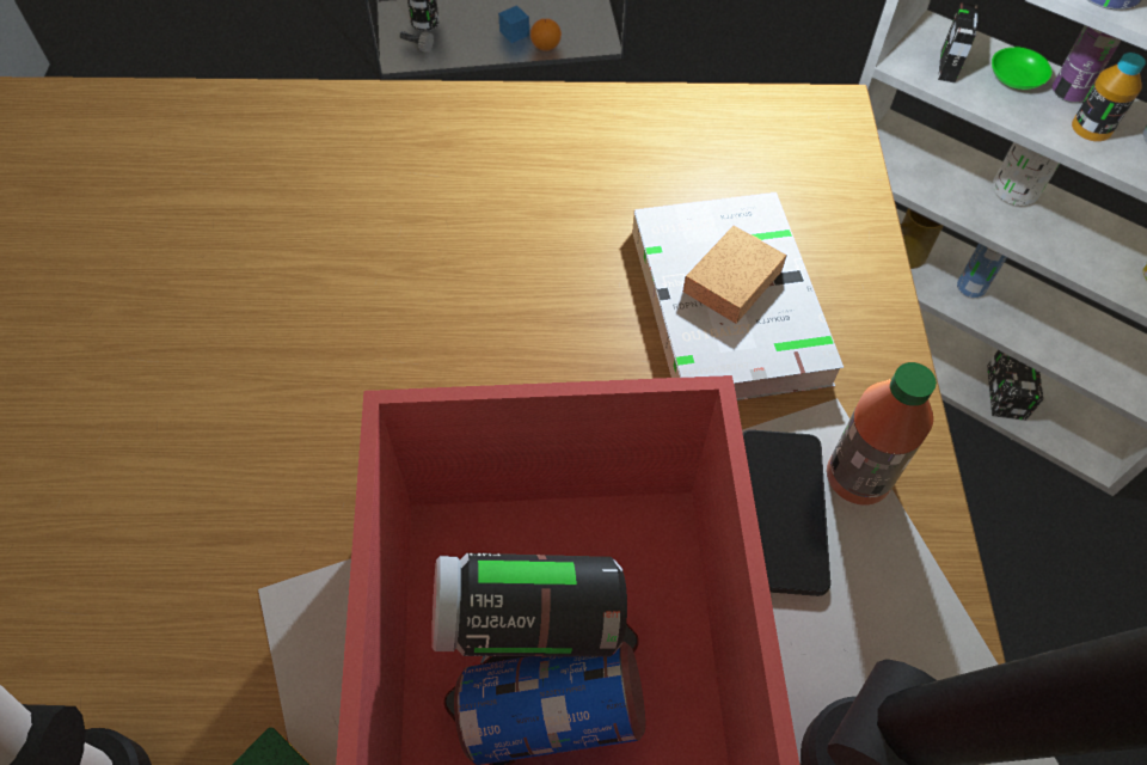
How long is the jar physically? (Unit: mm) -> 123
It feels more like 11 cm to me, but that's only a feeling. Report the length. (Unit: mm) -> 123
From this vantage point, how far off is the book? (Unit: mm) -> 862
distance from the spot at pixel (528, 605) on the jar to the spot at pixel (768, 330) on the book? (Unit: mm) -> 386
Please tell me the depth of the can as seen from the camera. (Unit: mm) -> 626
